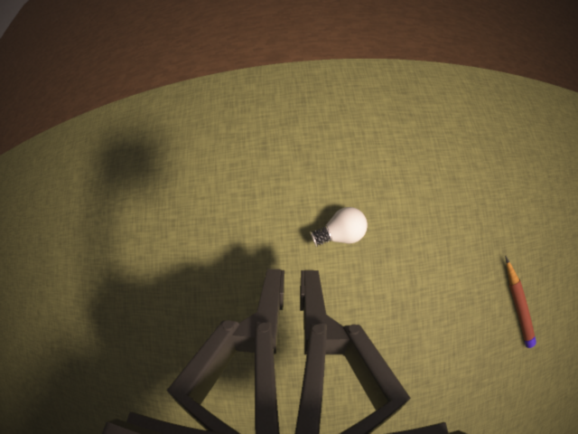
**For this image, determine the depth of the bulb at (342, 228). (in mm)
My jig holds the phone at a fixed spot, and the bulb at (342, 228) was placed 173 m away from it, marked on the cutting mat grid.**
About 173 mm, going by the photo. Is 173 m a typo?

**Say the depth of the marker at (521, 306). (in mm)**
Approximately 161 mm.

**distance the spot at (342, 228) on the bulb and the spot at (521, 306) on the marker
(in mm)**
Approximately 178 mm.

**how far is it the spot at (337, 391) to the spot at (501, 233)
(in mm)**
Approximately 189 mm.

